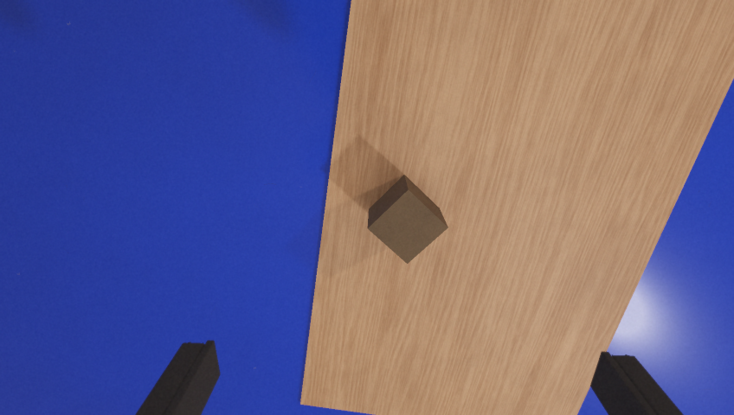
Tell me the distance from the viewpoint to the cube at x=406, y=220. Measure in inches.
roughly 7.7 inches
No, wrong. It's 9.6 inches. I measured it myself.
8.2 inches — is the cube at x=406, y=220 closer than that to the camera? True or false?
false
